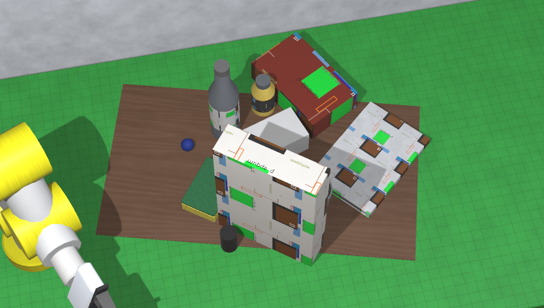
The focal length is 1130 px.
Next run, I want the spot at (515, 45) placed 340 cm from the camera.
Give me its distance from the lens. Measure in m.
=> Roughly 2.44 m
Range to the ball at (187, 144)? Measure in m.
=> Roughly 2.28 m
